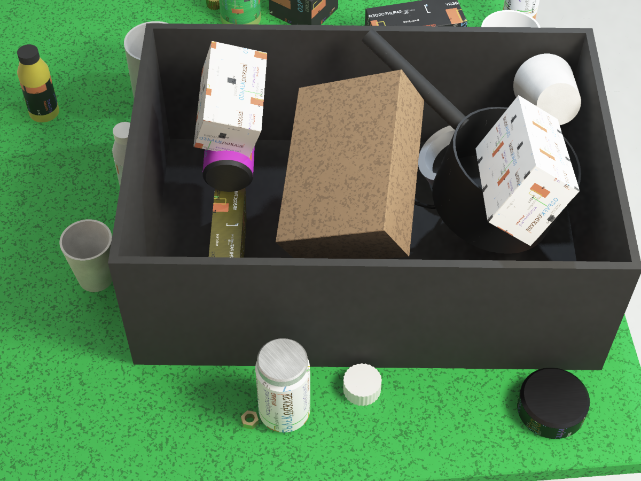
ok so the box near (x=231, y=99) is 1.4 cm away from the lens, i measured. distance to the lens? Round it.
1.4 cm can't be right. It looks like about 1.4 meters.

